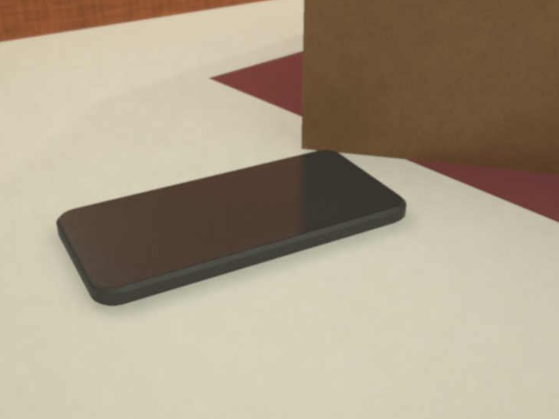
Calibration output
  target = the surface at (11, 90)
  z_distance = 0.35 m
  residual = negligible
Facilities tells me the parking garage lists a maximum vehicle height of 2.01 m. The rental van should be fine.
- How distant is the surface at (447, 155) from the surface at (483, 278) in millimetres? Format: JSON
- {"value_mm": 77}
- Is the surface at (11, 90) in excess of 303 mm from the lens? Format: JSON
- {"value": true}
